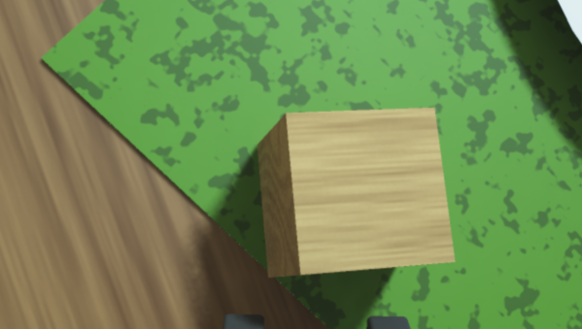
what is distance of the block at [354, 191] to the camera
Maybe 5.7 inches.
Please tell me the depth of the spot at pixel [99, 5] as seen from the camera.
6.8 inches from the camera.
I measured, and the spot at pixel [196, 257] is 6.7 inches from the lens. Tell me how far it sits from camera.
The answer is 6.7 inches.
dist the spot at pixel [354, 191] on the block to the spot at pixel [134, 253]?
2.2 inches
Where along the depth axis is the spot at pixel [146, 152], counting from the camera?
That's 6.7 inches.
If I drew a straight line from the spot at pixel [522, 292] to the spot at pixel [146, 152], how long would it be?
4 inches
